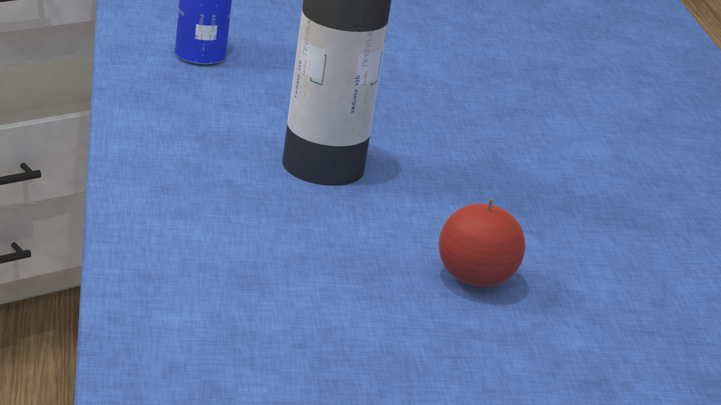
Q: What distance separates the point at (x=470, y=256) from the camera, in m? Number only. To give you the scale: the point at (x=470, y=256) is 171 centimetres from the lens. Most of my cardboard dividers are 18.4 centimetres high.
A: 1.71
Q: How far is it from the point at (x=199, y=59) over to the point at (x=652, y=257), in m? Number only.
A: 0.7
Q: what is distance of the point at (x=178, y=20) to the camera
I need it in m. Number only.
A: 2.17
